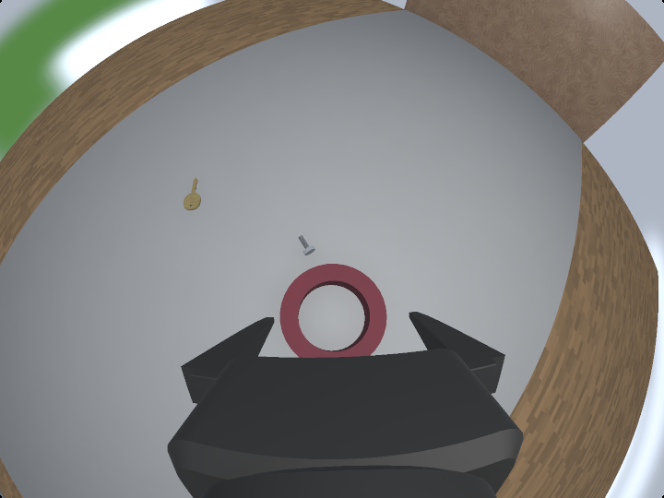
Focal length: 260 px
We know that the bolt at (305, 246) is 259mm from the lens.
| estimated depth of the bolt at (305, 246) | 259mm |
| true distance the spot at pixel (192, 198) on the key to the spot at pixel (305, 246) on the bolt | 149mm |
